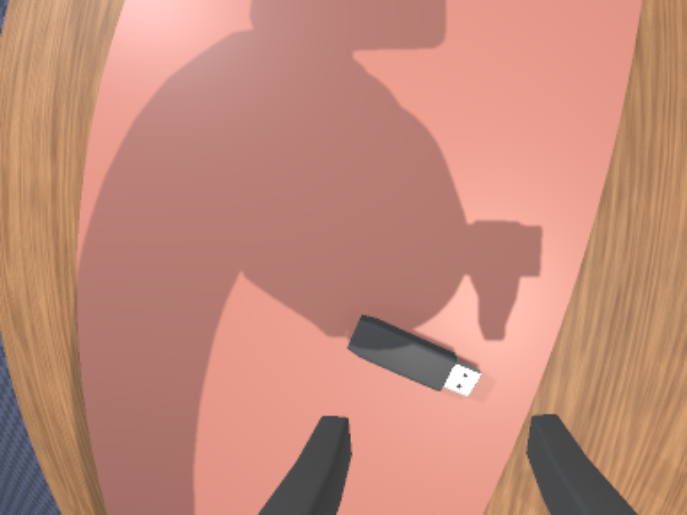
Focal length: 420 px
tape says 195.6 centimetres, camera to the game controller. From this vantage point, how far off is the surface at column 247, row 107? It's roughly 16.5 centimetres from the lens.
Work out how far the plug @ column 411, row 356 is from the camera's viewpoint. About 16 centimetres from the camera.
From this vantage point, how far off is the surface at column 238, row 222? Looks like 17.5 centimetres.
